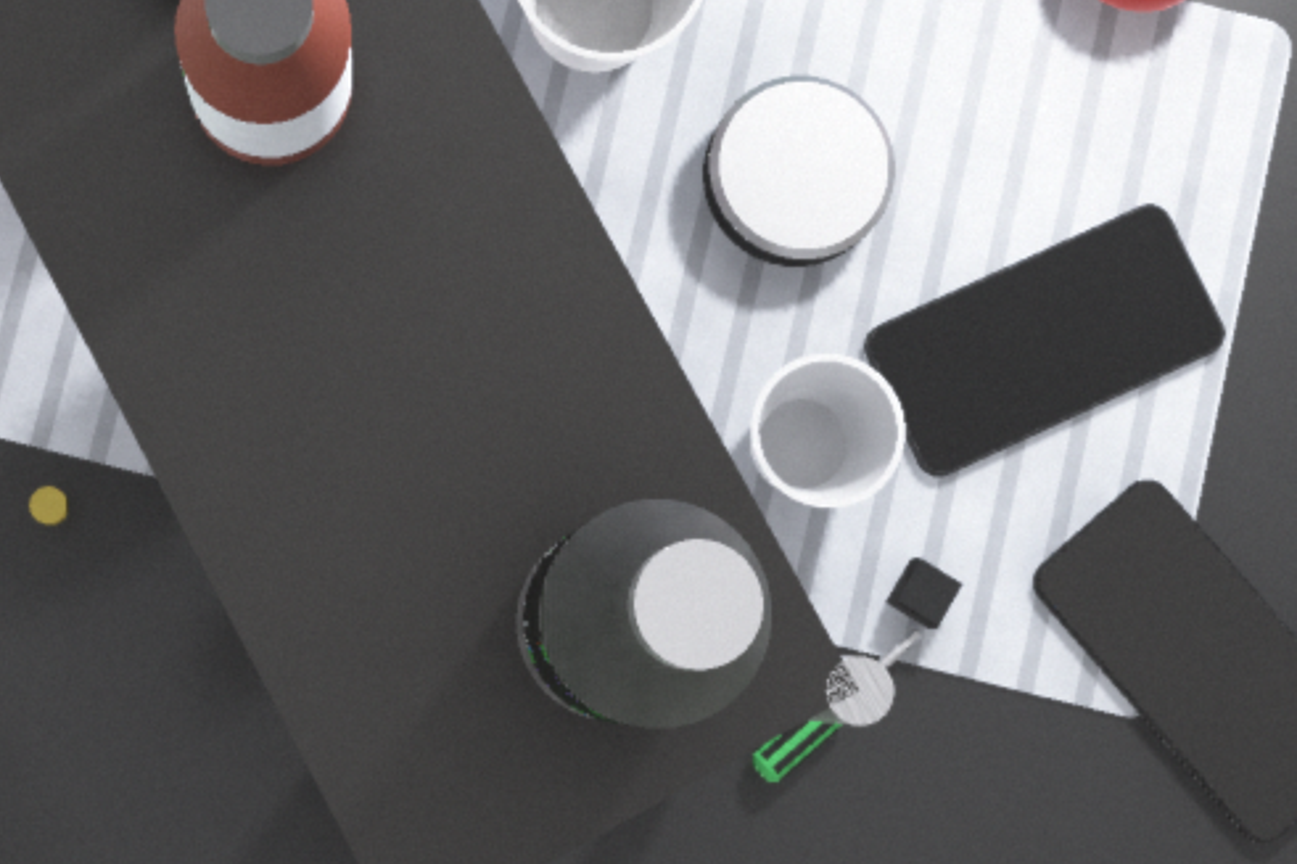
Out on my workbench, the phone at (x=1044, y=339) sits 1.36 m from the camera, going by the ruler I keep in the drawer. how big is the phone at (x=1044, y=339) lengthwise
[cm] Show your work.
Depth ≈ 136.0 cm, as given
Edge pixels: (901, 405), (1196, 270)
Size in pixels = √((1196 - 901)² + (405 - 270)²) = 324 px
Focal length ≈ 2960 px
True size = depth × size in pixels / focal length = 136.0 × 324 / 2960 = 14.9 cm
